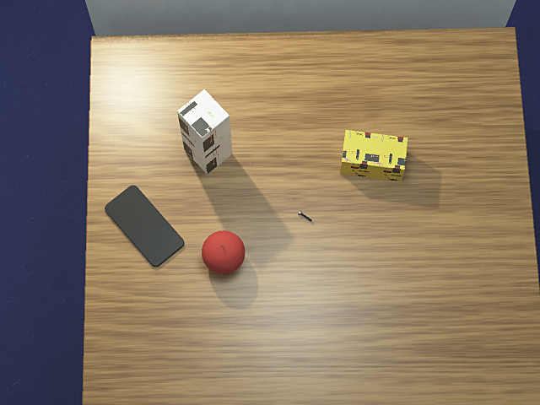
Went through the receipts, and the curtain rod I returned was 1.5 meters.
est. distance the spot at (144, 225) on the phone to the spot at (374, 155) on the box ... 0.46 meters
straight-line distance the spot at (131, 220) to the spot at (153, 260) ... 0.09 meters
